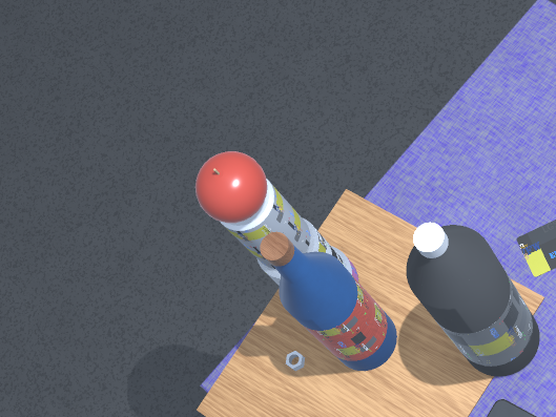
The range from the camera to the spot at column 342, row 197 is 1.74 m.
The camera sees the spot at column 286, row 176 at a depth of 2.58 m.
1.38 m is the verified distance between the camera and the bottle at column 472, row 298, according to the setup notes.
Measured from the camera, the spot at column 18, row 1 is 2.97 m away.
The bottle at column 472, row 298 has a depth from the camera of 1.38 m.
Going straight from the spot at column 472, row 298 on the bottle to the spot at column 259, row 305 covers 1.14 m.
